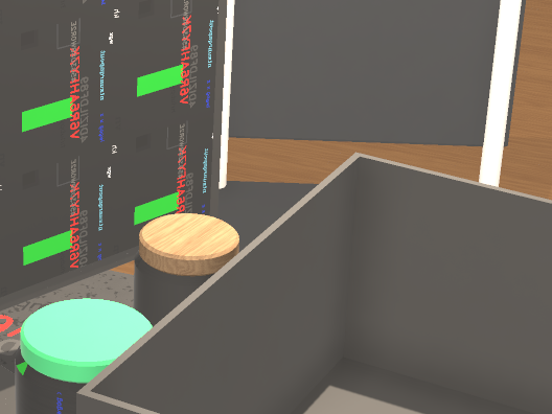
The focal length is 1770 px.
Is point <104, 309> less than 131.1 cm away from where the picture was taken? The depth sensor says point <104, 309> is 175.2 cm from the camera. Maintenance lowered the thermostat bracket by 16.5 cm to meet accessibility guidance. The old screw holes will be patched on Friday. no
